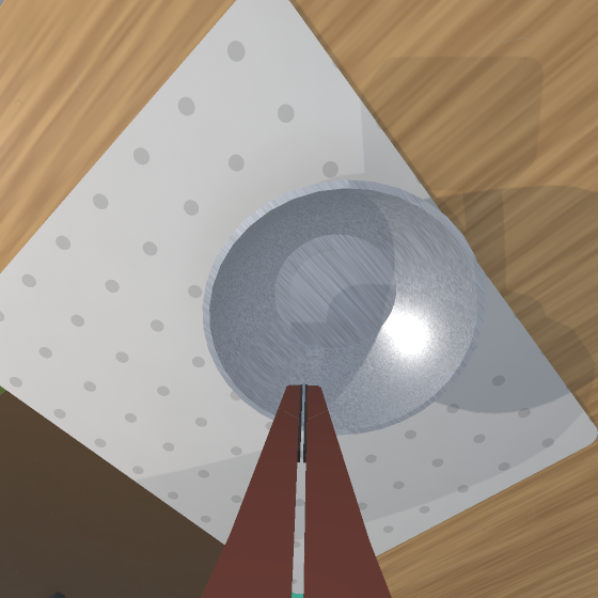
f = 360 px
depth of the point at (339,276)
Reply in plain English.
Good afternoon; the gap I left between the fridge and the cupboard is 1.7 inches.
The depth is 7.5 inches.

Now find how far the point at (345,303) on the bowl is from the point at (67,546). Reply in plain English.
approx 72.1 inches

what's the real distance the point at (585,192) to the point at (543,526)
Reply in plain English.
Around 9.5 inches, point to point.

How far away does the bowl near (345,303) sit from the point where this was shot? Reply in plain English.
That's 7.7 inches.

